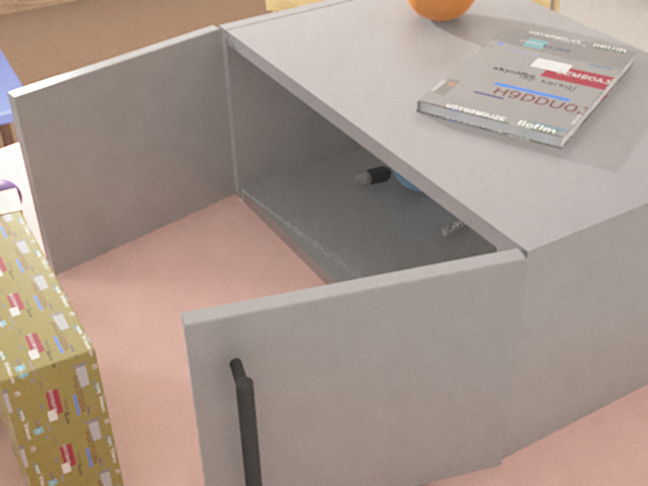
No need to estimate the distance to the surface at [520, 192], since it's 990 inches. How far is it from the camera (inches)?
990 inches can't be right. It looks like about 26.7 inches.
